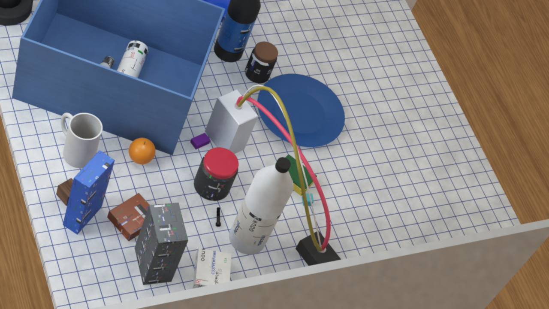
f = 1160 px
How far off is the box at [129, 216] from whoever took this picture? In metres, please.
Approximately 2.59 m

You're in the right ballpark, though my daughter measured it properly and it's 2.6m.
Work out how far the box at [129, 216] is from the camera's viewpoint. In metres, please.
2.6 m

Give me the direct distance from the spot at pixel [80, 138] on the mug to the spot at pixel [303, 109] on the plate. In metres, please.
Approximately 0.63 m

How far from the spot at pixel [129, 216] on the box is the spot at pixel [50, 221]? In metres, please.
Approximately 0.18 m

